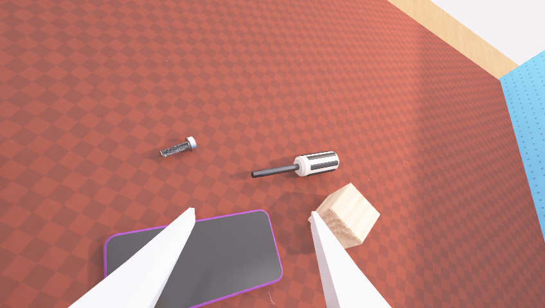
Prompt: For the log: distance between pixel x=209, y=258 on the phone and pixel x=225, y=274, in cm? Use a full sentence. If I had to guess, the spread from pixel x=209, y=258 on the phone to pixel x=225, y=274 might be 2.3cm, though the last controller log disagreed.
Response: The direct distance between pixel x=209, y=258 on the phone and pixel x=225, y=274 works out to 1.9 centimetres.

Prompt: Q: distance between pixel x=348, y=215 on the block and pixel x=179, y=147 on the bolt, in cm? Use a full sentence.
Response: In the real scene, pixel x=348, y=215 on the block and pixel x=179, y=147 on the bolt are separated by 18.2 centimetres, point to point.

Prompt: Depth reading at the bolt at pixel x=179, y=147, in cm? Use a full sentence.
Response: Measured from the camera, the bolt at pixel x=179, y=147 is 26.7 centimetres away.

